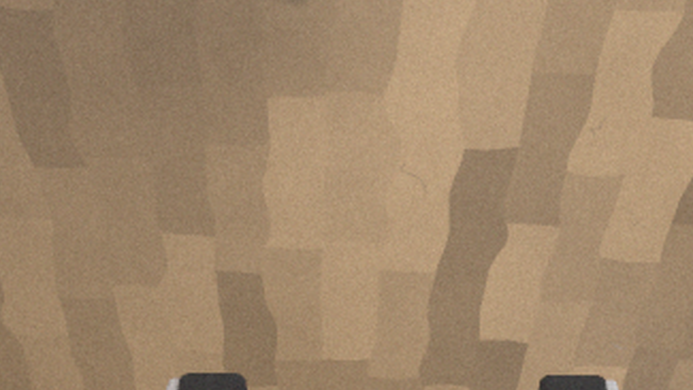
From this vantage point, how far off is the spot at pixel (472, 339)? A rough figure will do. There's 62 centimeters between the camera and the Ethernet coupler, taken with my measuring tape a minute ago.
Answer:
about 34 centimeters
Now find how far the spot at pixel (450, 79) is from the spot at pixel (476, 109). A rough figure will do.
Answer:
about 1 centimeter
